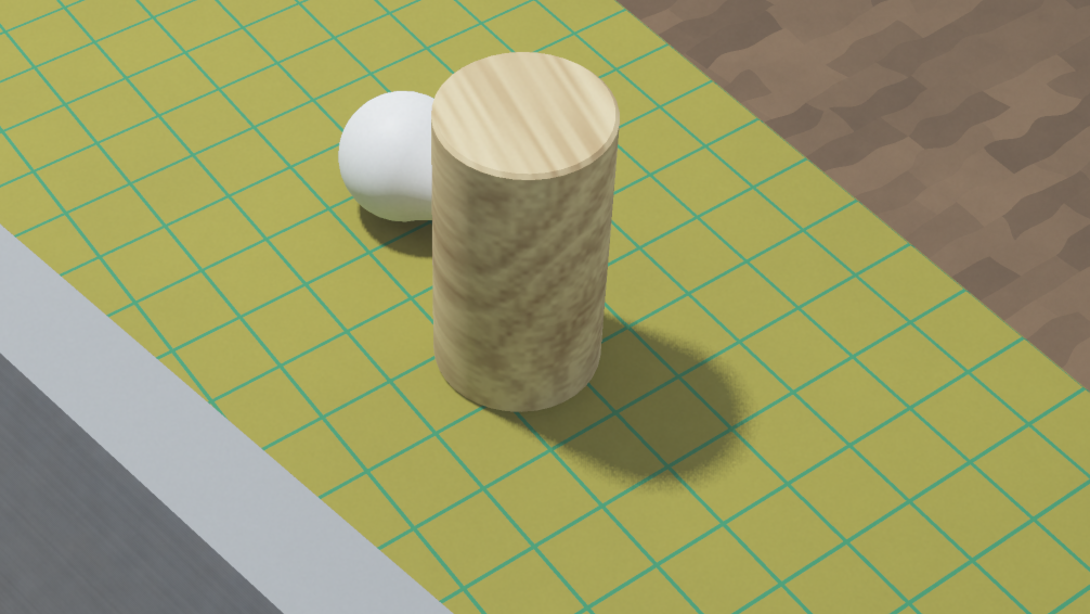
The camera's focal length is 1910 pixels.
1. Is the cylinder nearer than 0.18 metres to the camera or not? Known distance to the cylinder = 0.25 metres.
Nope
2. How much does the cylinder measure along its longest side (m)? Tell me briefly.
0.05 metres end to end.
